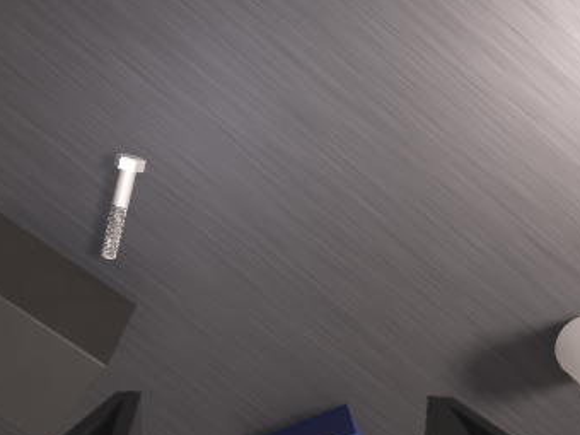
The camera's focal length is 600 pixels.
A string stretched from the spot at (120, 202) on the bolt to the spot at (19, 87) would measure 7.2 centimetres.
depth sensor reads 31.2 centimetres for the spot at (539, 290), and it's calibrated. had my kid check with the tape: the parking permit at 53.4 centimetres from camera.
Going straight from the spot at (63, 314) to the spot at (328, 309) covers 12.7 centimetres.
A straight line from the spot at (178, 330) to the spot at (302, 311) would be 6.3 centimetres long.
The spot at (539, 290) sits 31.2 centimetres from the camera.
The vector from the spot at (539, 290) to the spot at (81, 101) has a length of 24.1 centimetres.
